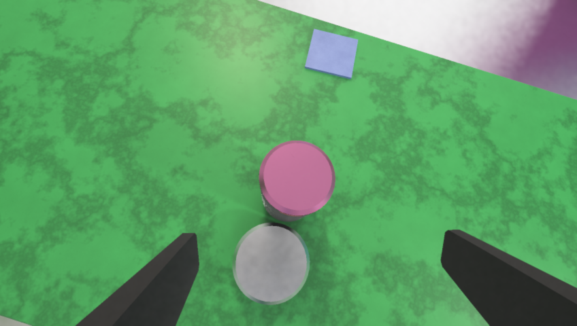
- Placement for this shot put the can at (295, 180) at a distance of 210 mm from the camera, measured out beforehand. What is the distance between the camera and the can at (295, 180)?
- The stated value is 210 mm.
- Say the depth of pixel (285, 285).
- Depth: 267 mm.
